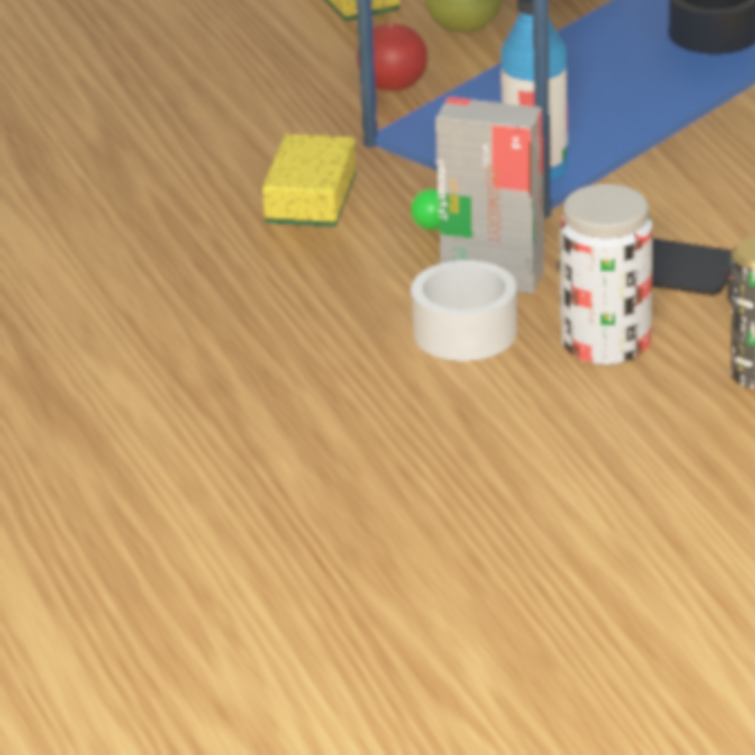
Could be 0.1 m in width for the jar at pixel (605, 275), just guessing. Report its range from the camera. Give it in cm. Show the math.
True size ≈ 7.8 cm
Opposite edges: (562, 275), (650, 275)
Size in pixels = 650 − 562 = 88 px
Focal length ≈ 3290 px
Depth = focal length × true size / size in pixels = 3290 × 7.8 / 88 = 291.6 cm
